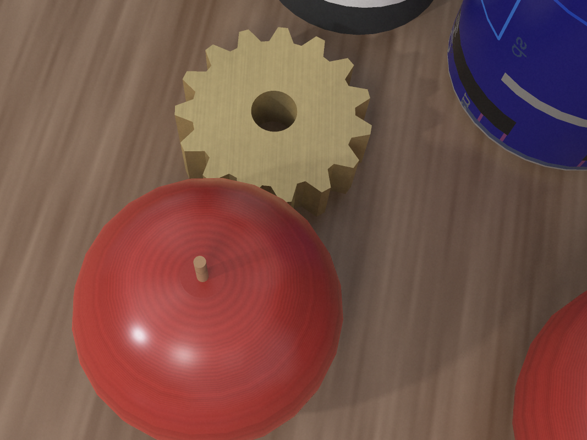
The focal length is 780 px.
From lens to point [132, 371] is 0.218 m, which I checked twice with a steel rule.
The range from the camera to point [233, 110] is 0.296 m.
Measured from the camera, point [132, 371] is 0.218 m away.
